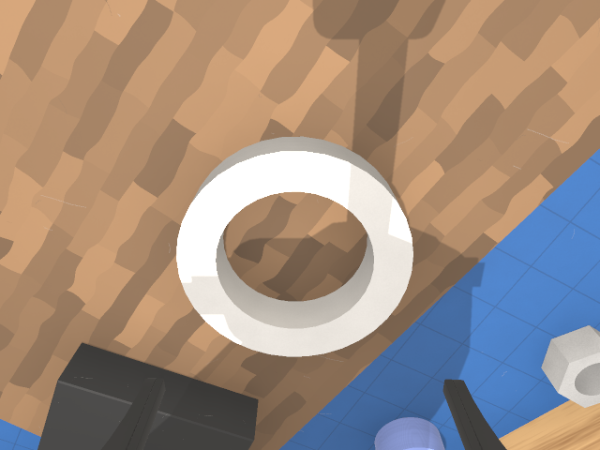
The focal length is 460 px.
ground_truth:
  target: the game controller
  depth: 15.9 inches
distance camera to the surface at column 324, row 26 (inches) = 7.7
